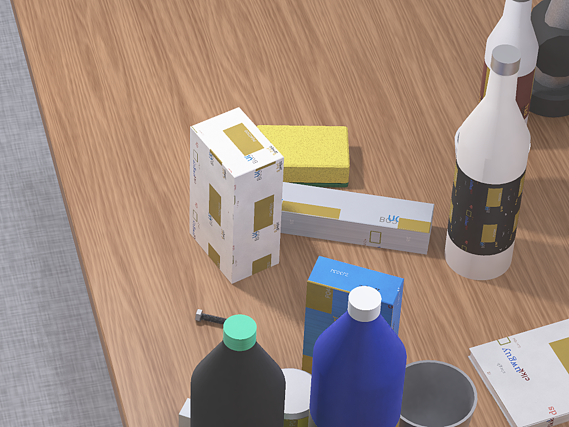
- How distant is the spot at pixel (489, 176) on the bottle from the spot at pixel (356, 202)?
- Around 0.2 m.
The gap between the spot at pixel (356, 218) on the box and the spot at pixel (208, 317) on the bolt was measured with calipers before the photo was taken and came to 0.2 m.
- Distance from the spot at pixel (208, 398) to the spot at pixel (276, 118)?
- Around 0.7 m.
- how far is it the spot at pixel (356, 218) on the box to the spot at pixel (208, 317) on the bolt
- 0.2 m.
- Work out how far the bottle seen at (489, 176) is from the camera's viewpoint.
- Around 2.2 m.
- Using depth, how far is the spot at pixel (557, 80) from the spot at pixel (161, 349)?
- Around 0.6 m.
